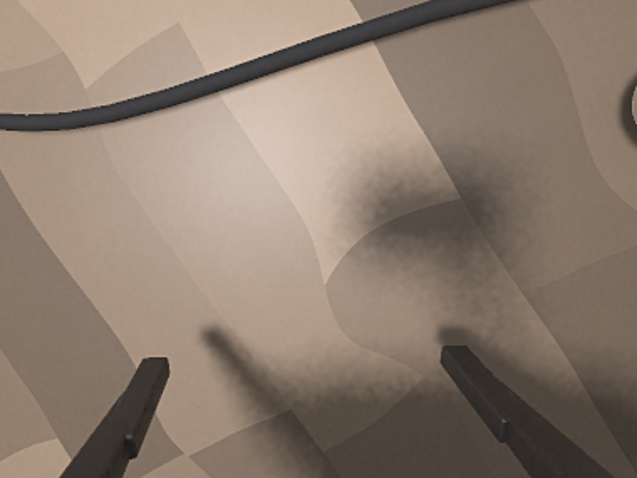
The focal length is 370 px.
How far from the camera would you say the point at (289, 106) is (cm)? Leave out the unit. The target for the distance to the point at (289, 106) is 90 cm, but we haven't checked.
13.7
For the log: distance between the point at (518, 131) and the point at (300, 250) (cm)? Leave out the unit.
8.9
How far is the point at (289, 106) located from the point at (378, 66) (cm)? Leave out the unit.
3.5
